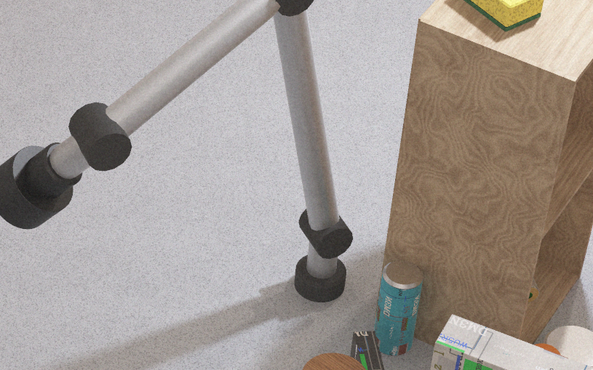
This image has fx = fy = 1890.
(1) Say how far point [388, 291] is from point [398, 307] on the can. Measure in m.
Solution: approx. 0.03 m
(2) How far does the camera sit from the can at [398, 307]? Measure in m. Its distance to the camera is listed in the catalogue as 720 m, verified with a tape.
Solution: 720 m can't be right. It looks like about 2.45 m.
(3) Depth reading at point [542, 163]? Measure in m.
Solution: approx. 2.26 m
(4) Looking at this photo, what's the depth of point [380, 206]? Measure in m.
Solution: approx. 2.74 m
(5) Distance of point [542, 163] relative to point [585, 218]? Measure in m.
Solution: approx. 0.35 m
